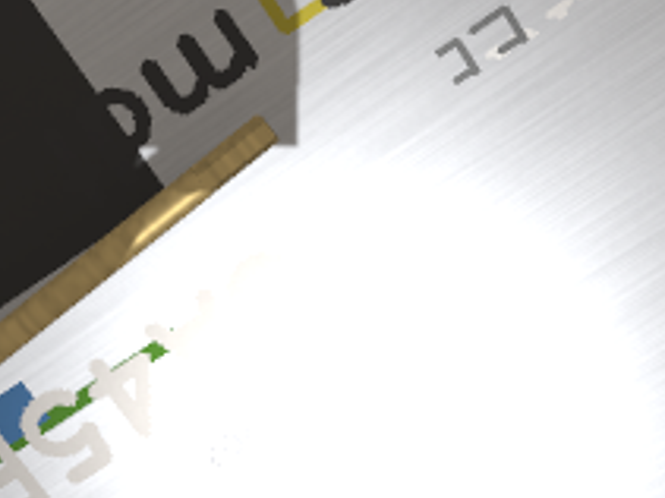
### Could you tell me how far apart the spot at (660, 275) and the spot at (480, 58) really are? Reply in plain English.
It's about 0.036 metres.

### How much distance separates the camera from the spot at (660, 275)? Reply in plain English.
Roughly 0.178 metres from the viewpoint.

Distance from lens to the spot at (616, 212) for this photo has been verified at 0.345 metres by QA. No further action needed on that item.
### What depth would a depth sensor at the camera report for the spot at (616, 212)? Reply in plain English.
It's 0.345 metres.

